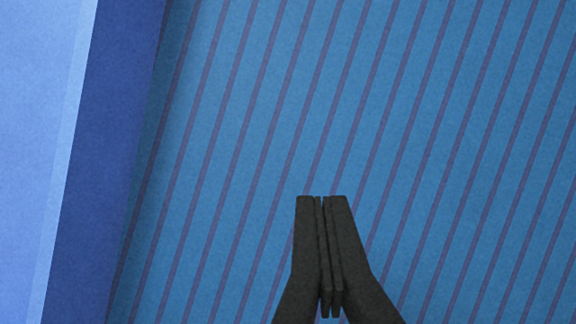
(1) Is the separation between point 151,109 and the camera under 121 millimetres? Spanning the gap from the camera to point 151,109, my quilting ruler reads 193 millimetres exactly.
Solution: no
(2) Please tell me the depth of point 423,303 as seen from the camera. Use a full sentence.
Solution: The distance between the lens and point 423,303 is 205 millimetres.
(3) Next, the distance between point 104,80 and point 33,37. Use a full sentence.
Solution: The 3D distance between point 104,80 and point 33,37 comes to 82 millimetres.
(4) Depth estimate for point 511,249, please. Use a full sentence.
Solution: The distance between the lens and point 511,249 is 204 millimetres.
